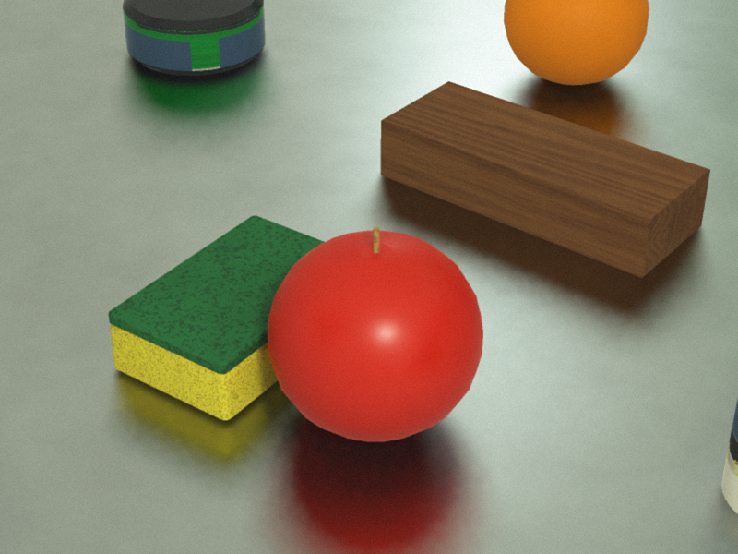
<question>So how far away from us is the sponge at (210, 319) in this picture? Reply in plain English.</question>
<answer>It's roughly 566mm from the lens.</answer>
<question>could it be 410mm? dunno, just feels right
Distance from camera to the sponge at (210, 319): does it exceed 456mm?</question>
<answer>Yes</answer>
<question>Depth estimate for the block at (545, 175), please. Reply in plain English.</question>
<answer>Roughly 663mm.</answer>
